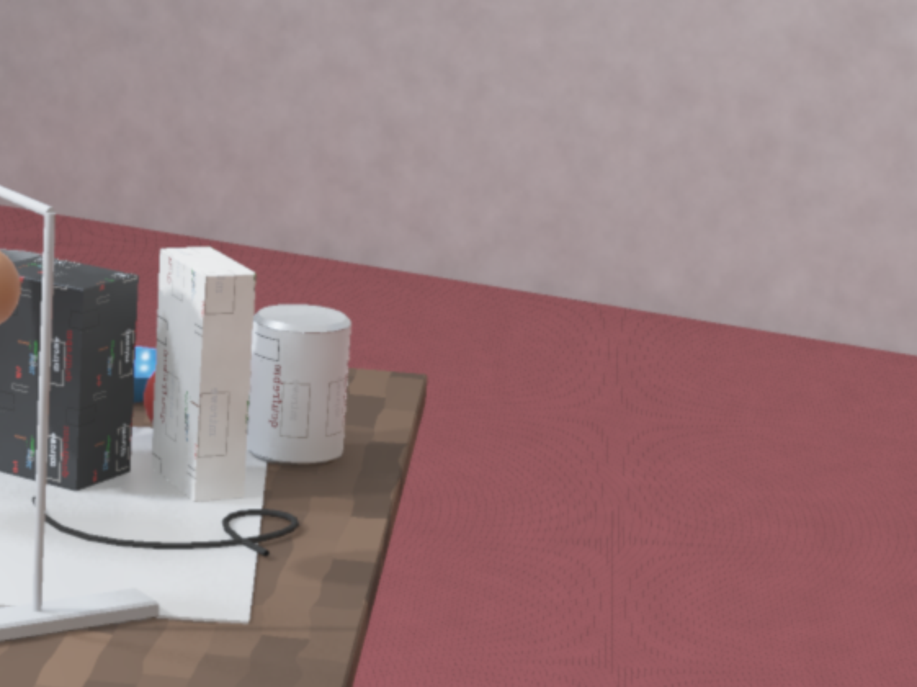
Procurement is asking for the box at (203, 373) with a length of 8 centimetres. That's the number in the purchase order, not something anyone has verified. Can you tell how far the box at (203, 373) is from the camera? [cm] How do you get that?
Physical size: about 18.4 cm
Opposite edges: (195, 501), (209, 248)
Apparent size = sqrt((209 - 195)^2 + (501 - 248)^2) = 253 px
Focal length: about 2720 px
Depth = focal length * physical size / apparent size = 2720 * 18.4 / 253 = 197.8 cm
